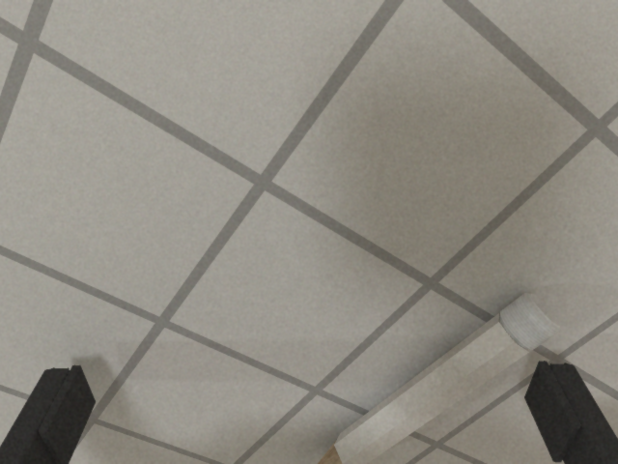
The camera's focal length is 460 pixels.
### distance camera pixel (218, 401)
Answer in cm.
Around 13 centimetres.

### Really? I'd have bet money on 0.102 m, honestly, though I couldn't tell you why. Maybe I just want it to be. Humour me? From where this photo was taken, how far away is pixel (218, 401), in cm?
The depth is 13 centimetres.

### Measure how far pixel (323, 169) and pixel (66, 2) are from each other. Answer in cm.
That's roughly 5.1 centimetres.

